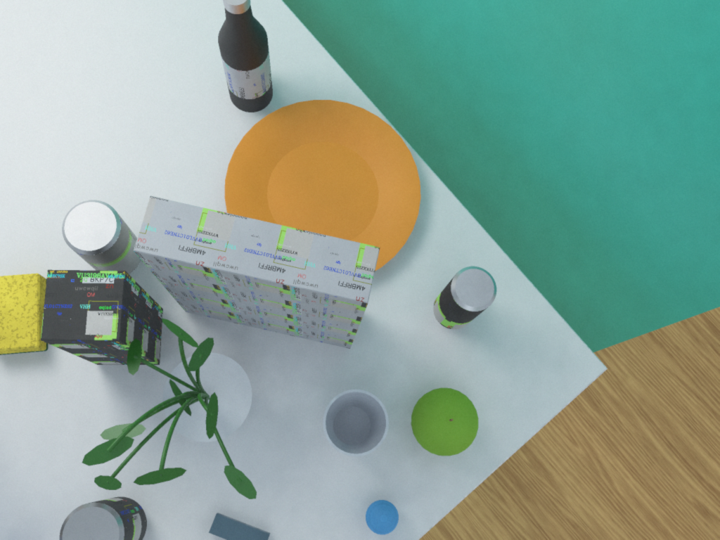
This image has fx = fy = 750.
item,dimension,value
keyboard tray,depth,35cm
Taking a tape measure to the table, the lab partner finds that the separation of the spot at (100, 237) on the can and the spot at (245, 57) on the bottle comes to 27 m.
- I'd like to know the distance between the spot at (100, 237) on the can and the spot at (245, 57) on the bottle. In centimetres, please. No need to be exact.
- 27 m can't be right. It looks like about 27cm.
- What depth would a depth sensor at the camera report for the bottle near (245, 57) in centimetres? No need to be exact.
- about 89cm
